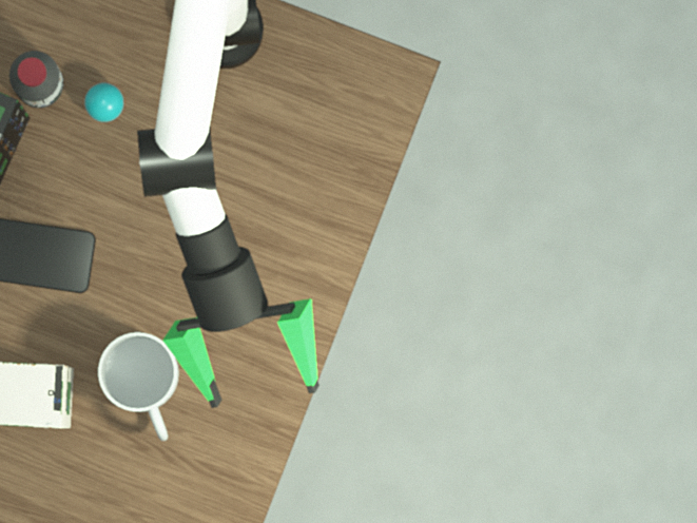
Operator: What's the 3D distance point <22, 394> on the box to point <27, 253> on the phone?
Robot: approximately 0.7 ft
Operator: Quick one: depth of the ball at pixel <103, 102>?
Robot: approximately 10.3 ft
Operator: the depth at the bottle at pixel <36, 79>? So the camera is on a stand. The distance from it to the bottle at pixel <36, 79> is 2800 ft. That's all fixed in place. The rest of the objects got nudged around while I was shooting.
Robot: That 2800 ft doesn't fit this picture. I'd estimate 10.1 ft.
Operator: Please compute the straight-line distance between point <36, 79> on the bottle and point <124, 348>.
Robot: approximately 1 ft
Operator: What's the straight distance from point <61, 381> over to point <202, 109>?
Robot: approximately 1.4 ft
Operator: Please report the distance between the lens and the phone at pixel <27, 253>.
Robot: approximately 10.4 ft
